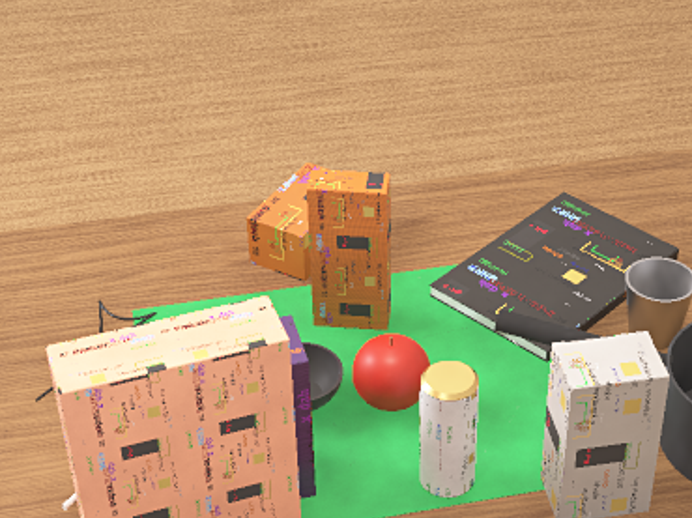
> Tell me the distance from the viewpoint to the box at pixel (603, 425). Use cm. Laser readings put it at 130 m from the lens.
130 m can't be right. It looks like about 128.8 centimetres.
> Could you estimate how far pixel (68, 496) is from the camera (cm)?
Approximately 140.8 centimetres
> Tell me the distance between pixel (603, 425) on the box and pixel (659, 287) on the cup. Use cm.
Approximately 32.4 centimetres
